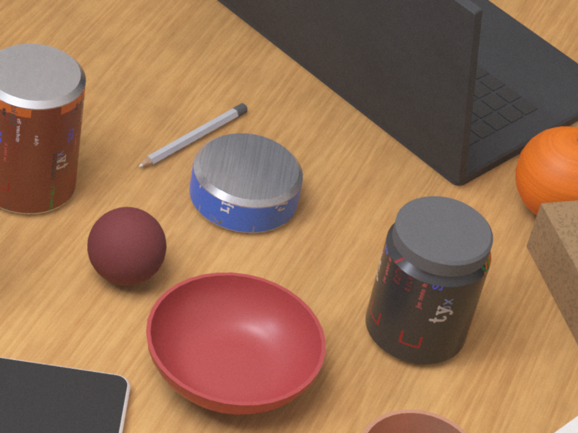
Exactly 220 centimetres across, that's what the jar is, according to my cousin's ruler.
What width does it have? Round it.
Roughly 7 centimetres. The 220 centimetres figure must have the wrong number or unit.
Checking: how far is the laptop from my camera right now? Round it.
132 centimetres
